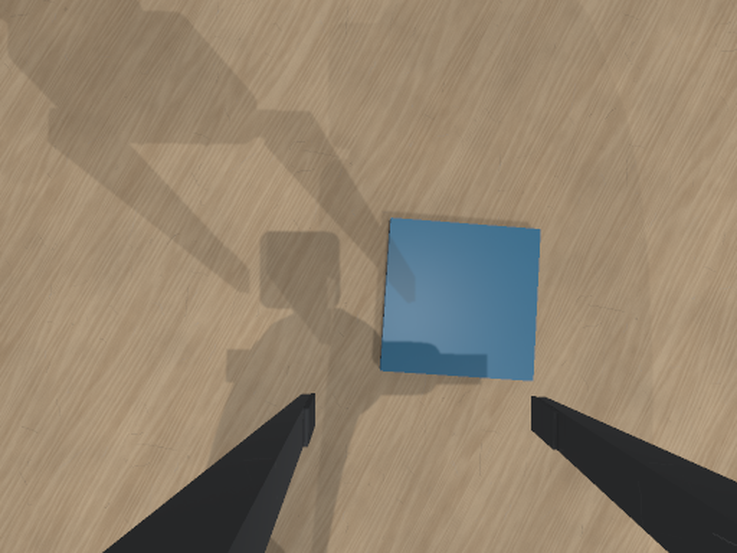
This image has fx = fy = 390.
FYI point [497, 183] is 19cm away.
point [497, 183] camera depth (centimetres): 19
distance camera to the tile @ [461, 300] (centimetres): 18
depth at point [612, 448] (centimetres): 8.5
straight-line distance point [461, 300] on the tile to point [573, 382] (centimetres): 6.9
